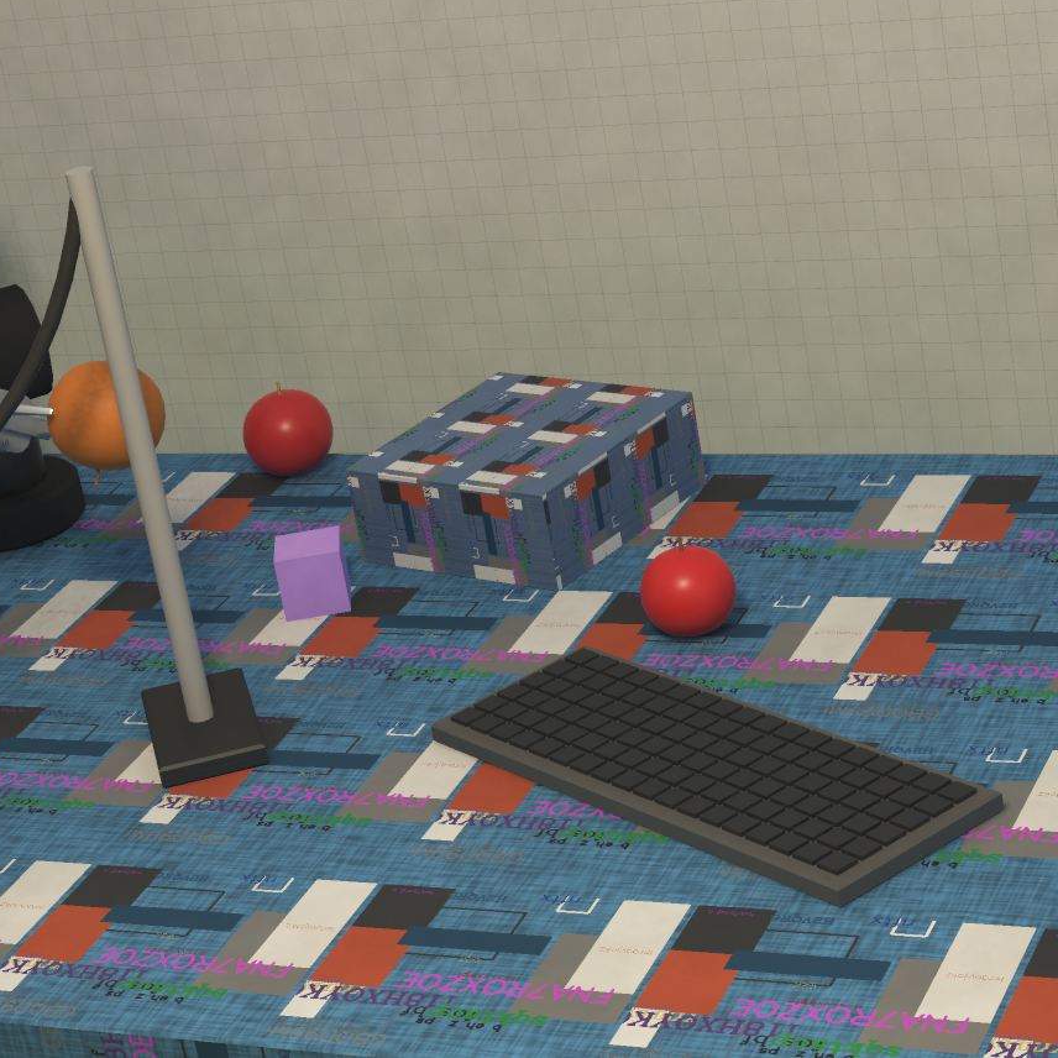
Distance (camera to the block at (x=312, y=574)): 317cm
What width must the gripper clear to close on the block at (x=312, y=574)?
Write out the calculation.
Distance ≈ 317.0 cm (your figure)
Opposite edges: (276, 579), (346, 568)
Size in the image = √((346 - 276)² + (579 - 568)²) = 71 px
Focal length ≈ 3350 px
Physical size = distance · size in the image / focal length = 317.0 · 71 / 3350 = 6.7 cm
